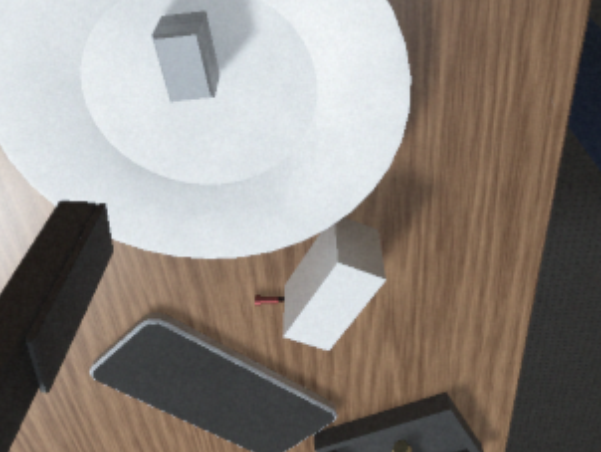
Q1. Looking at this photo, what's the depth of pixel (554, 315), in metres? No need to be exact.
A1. ~1.44 metres

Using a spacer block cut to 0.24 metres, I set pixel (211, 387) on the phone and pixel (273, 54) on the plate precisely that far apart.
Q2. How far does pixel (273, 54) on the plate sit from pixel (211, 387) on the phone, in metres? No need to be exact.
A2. 0.24 metres

